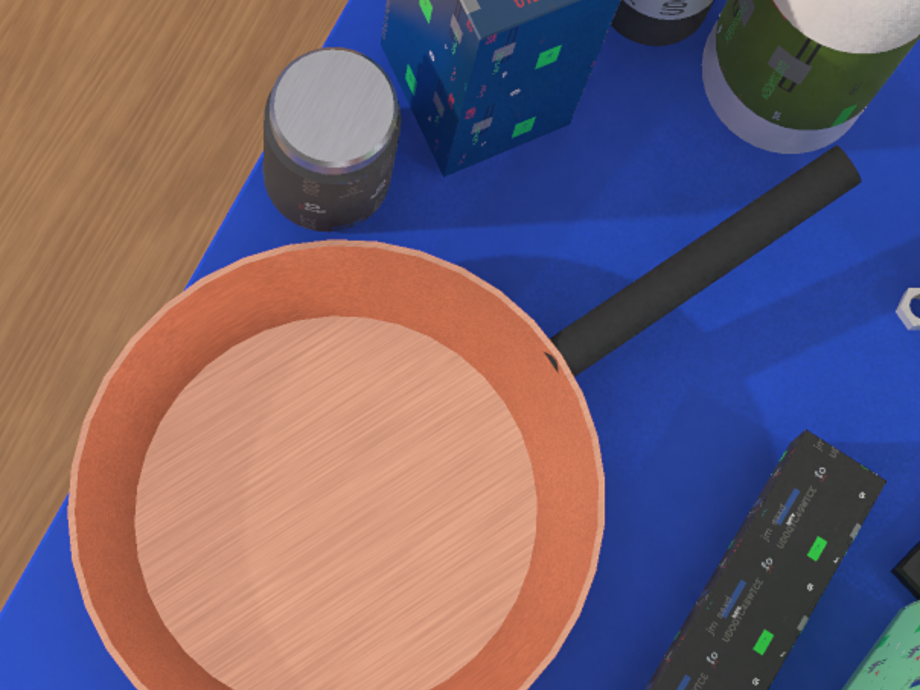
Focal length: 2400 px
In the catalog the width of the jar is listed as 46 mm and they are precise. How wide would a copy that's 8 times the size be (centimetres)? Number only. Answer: 36.8
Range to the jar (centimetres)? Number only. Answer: 79.9
